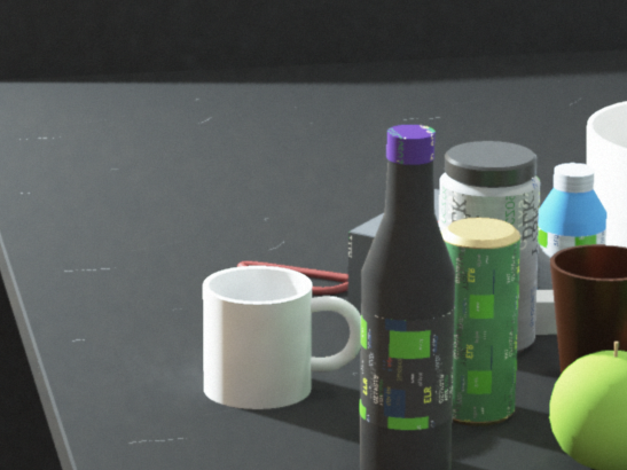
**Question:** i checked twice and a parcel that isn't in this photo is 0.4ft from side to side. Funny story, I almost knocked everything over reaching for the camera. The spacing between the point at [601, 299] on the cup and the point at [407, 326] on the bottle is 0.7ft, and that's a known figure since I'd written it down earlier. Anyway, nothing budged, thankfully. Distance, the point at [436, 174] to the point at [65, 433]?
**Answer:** 2.1ft.

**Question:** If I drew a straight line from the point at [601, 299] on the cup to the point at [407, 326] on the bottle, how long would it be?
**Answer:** 0.7ft.

